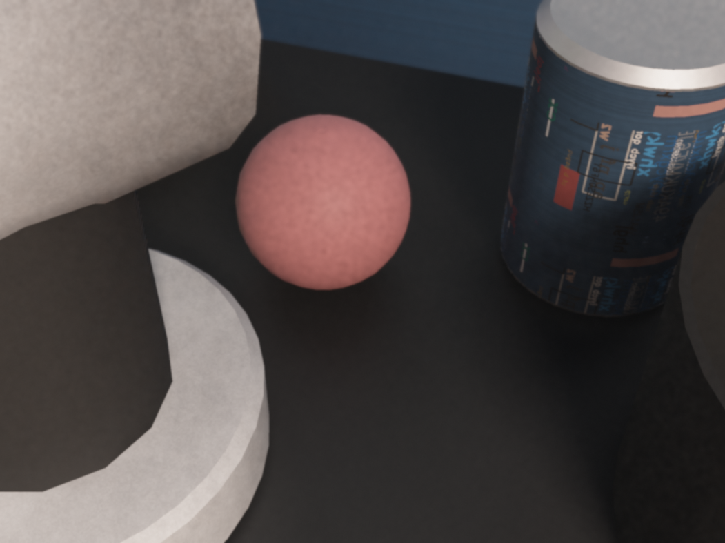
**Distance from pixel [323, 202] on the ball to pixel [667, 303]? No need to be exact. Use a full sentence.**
As the crow flies, pixel [323, 202] on the ball to pixel [667, 303] is 12 centimeters.

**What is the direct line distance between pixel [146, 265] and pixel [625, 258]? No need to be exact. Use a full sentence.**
Going straight from pixel [146, 265] to pixel [625, 258] covers 17 centimeters.

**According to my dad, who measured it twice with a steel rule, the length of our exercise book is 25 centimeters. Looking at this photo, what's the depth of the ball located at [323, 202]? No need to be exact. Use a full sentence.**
The distance from the camera to the ball located at [323, 202] is 32 centimeters.

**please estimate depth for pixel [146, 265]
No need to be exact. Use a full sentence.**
The distance between the lens and pixel [146, 265] is 25 centimeters.

